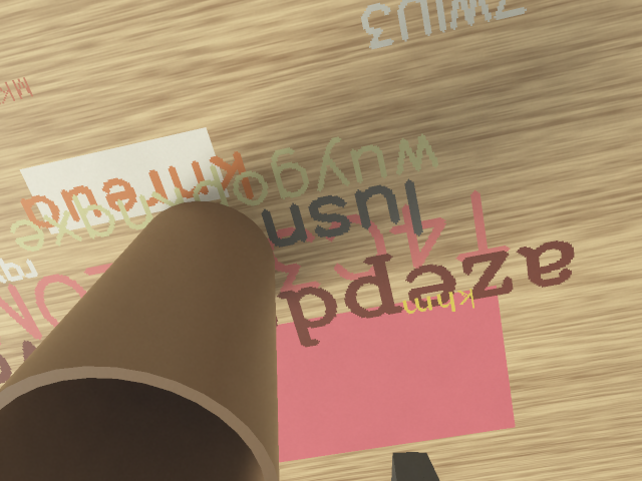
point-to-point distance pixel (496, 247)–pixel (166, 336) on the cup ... 130 millimeters
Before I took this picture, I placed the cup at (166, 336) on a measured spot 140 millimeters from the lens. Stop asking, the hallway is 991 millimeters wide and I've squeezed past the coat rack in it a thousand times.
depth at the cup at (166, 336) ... 140 millimeters
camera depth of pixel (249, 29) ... 191 millimeters
